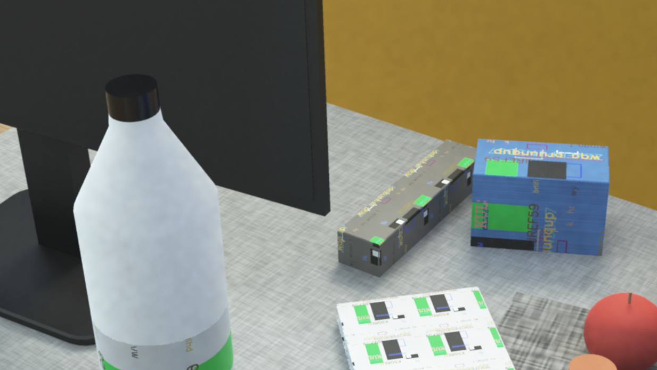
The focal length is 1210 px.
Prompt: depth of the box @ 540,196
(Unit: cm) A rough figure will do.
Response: 105 centimetres

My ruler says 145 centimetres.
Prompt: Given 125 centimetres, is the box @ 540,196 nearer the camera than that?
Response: no

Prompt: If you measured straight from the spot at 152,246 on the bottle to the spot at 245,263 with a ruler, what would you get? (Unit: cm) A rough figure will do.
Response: 52 centimetres

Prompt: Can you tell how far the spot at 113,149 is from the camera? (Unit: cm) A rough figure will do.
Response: 97 centimetres

